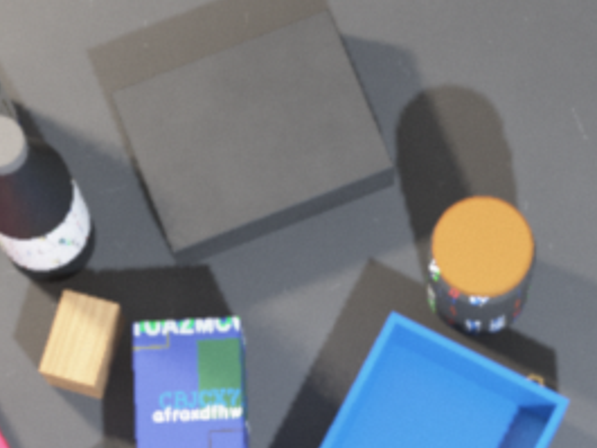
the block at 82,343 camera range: 5.4 ft
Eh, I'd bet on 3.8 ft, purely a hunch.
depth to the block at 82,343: 5.4 ft
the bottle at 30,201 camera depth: 5.1 ft
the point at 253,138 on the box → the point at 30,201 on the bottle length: 0.6 ft
